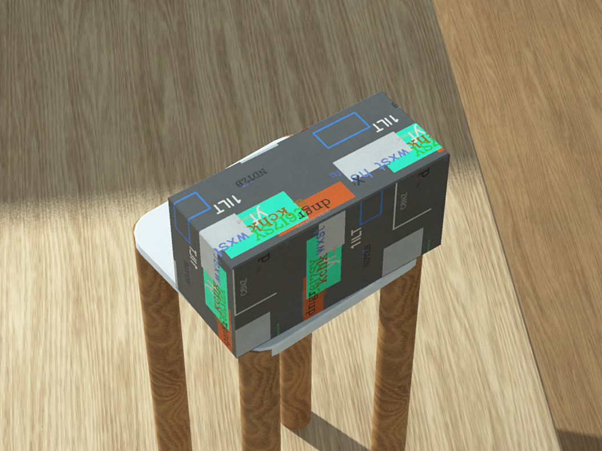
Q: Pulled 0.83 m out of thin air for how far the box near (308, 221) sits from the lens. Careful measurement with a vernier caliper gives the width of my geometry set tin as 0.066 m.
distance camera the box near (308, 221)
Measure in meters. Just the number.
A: 0.732
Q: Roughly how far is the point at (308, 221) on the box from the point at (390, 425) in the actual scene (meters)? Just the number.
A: 0.225
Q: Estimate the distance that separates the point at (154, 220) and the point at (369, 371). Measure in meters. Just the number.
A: 0.297
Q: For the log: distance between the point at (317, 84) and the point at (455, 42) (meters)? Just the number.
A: 1.368
